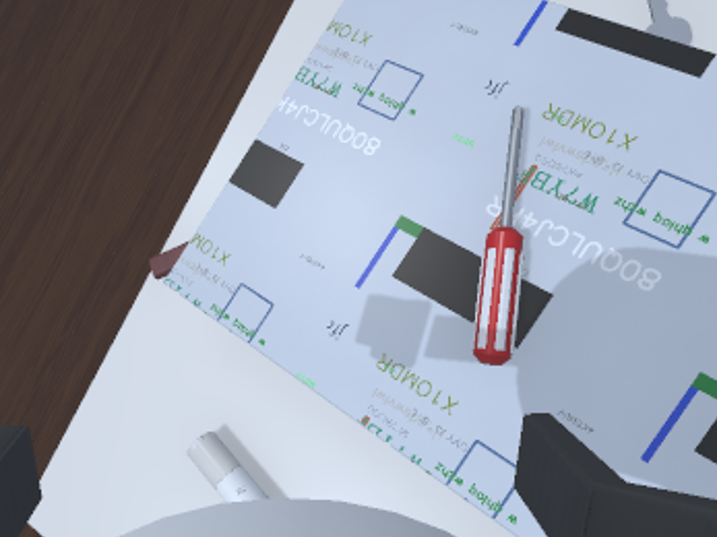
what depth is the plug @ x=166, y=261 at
~36.6 cm

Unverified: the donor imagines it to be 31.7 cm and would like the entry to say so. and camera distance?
~36.6 cm

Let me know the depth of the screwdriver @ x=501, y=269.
~22.8 cm

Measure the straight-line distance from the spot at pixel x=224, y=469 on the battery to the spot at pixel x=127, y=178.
~137.9 cm

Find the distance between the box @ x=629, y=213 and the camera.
~23.9 cm

